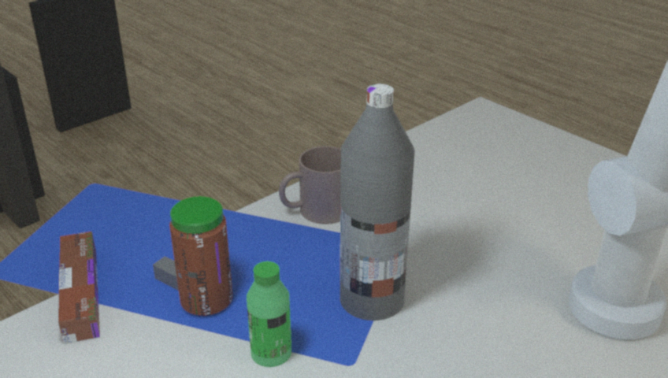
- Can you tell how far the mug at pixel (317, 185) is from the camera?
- Around 114 centimetres
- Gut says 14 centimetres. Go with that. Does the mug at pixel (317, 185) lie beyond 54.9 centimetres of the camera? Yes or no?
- Yes
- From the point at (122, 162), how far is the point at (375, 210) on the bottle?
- Around 214.8 centimetres
